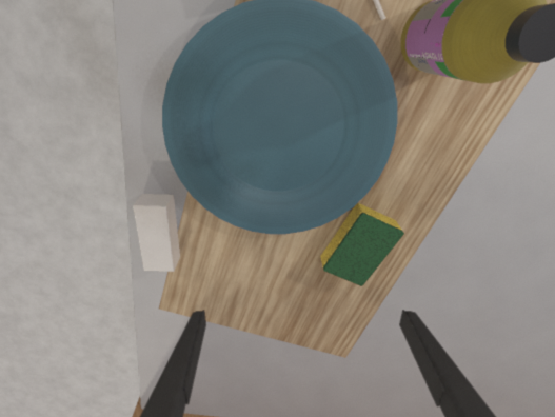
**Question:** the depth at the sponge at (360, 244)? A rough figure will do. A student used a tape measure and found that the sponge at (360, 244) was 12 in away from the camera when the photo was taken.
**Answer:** That's 12 in.

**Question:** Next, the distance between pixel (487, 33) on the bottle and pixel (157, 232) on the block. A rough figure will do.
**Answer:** Straight line: 10 in.

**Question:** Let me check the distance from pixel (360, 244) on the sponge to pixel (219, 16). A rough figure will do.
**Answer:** I get 8 in.

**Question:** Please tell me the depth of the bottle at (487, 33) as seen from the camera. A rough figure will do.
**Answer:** 7 in from the camera.

